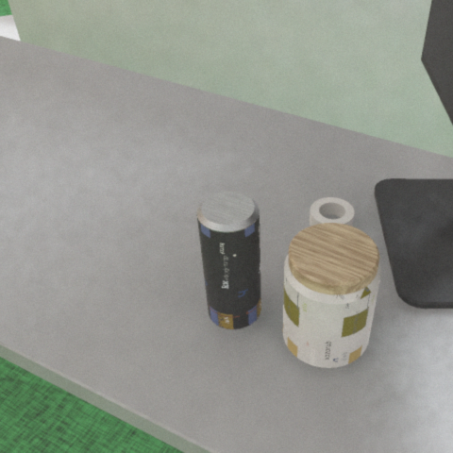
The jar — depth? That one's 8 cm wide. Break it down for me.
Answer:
Actual size = 8.0 cm, as given
Opposite edges: (283, 293), (376, 296)
Size in the image = √((376 - 283)² + (296 - 293)²) = 93 px
Focal length ≈ 540 px
Depth = focal length × actual size / size in the image = 540 × 8.0 / 93 = 46.5 cm
